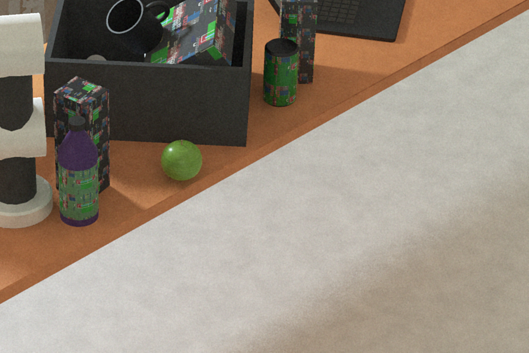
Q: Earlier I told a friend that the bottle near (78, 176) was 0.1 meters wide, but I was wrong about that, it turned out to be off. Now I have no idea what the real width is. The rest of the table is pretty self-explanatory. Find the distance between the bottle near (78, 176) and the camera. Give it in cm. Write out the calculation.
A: Actual span ≈ 6.9 cm
Edges: (58, 172), (98, 170)
Span in the image = √((98 − 58)² + (172 − 170)²) = 40 px
Focal length ≈ 1860 px
Distance from the camera = focal length × actual span ÷ span in the image = 1860 × 6.9 ÷ 40 = 320.9 cm
